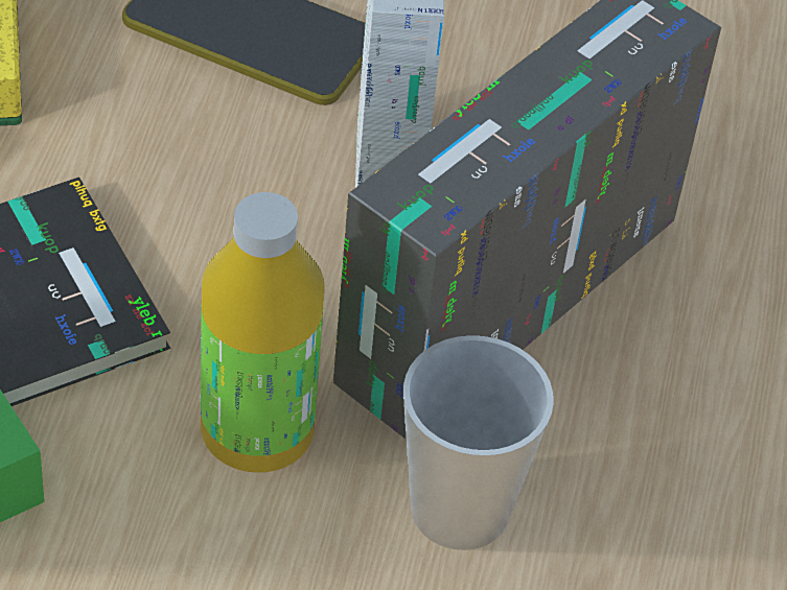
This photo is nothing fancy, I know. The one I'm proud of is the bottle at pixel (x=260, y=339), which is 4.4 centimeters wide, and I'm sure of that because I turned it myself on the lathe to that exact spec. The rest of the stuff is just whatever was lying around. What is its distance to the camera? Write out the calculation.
Real size = 4.4 cm (as stated)
Edge pixels: (201, 330), (321, 334)
Size in pixels = √((321 - 201)² + (334 - 330)²) = 120 px
Focal length ≈ 2360 px
Depth = focal length × real size / size in pixels = 2360 × 4.4 / 120 = 86.5 cm
